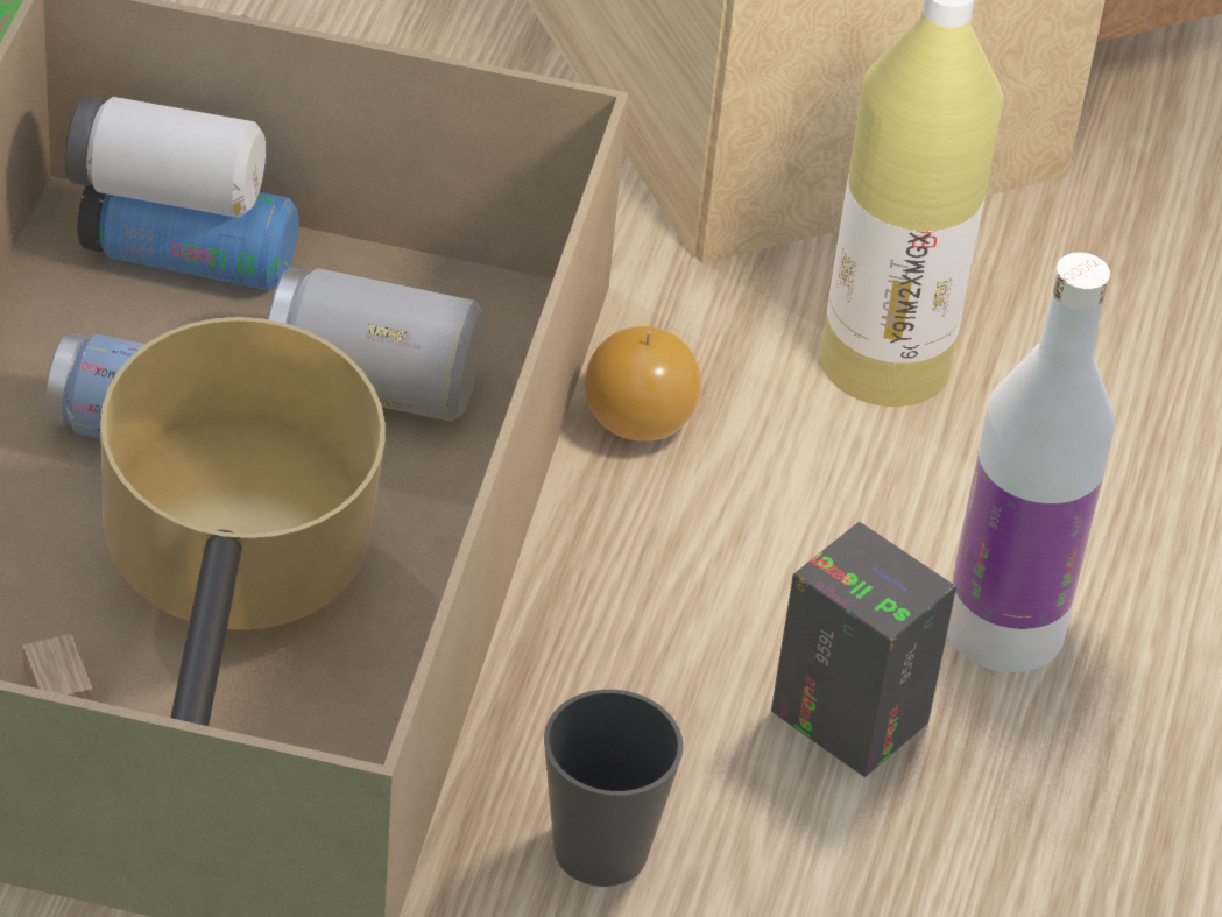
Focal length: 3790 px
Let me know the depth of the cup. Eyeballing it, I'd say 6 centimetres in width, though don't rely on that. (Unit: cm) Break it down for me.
Physical size: about 6.9 cm
Opposite edges: (549, 788), (670, 788)
Size in pixels = 670 - 549 = 121 px
Depth = focal length * physical size / size in pixels = 3790 * 6.9 / 121 = 216.1 cm
